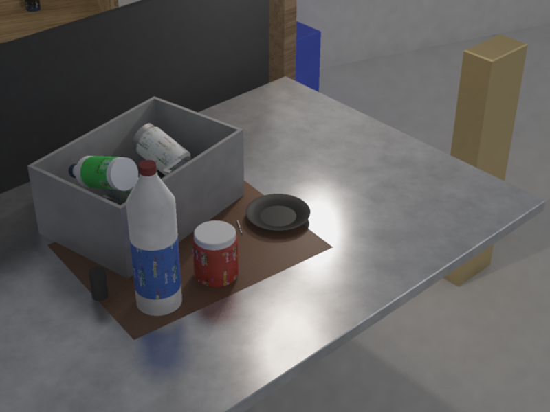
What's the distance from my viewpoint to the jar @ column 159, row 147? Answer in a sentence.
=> Relative to the camera, the jar @ column 159, row 147 sits at a depth of 6.6 ft.
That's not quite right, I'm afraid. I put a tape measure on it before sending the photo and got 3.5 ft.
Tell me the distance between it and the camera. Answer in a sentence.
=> The depth of the jar @ column 159, row 147 is 3.5 ft.
